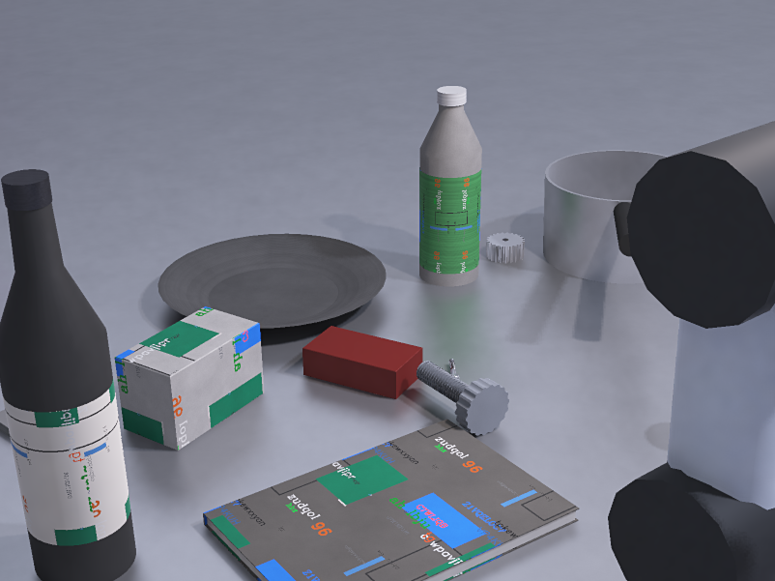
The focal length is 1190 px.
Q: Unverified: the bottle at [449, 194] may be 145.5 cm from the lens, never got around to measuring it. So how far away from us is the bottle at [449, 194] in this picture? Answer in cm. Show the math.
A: True span ≈ 21.4 cm
Edge pixels: (450, 86), (450, 285)
Span in the image = 285 - 86 = 199 px
Distance from the camera = focal length * true span / span in the image = 1190 * 21.4 / 199 = 128.0 cm
